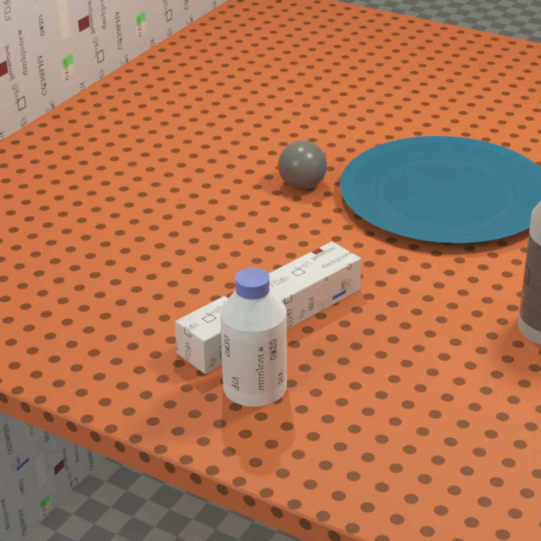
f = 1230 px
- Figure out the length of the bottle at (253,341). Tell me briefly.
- Looks like 128 mm.
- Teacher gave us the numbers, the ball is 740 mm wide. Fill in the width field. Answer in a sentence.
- 740 mm can't be right. It looks like about 55 mm.
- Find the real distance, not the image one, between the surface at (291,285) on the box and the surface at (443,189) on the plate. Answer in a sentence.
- It comes to 303 mm.
